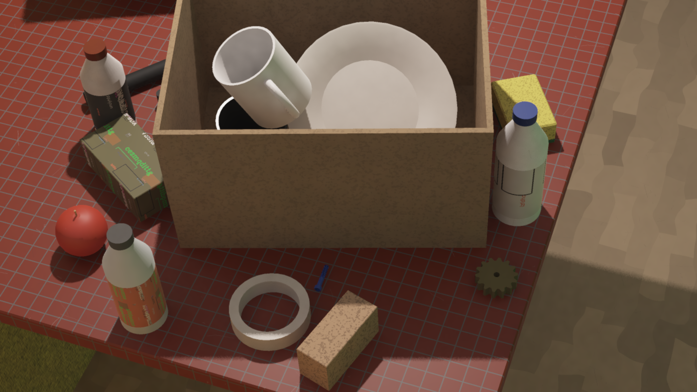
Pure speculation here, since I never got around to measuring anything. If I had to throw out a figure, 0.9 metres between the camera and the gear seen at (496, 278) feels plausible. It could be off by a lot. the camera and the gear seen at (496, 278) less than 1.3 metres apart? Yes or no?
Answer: no
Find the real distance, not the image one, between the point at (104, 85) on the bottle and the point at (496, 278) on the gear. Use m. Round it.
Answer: 0.6
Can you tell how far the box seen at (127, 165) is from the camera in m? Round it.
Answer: 1.7
